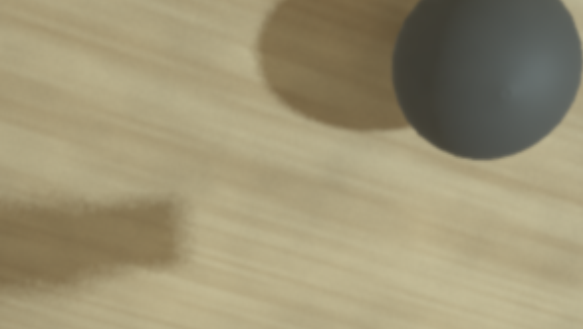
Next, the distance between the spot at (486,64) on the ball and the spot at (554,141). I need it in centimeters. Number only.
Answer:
6.1
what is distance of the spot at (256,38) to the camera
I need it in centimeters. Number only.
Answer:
17.7
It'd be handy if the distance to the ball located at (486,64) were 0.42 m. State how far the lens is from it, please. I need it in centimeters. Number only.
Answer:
13.5
